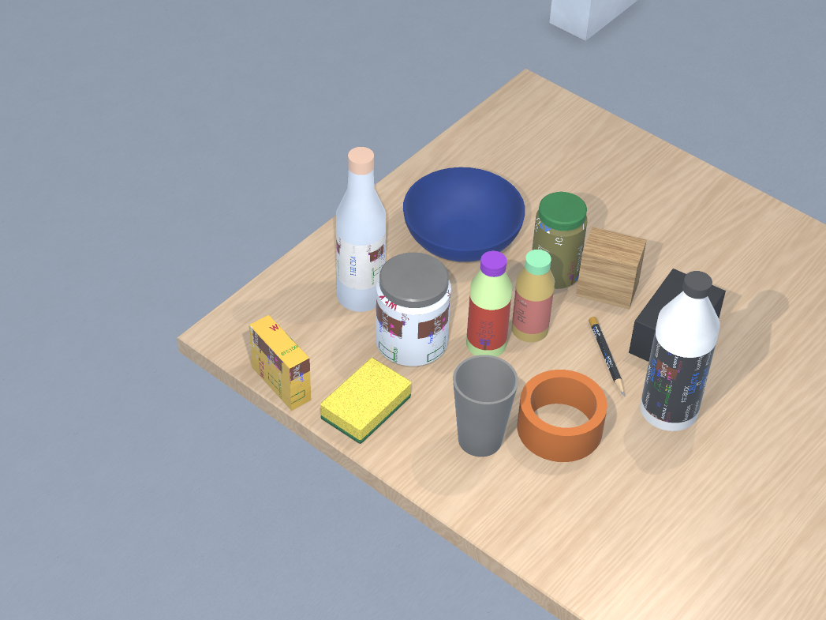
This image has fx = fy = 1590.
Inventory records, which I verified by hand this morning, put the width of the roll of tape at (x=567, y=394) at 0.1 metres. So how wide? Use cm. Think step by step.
True size = 10.0 cm, as given
So the width is 10.0 cm.
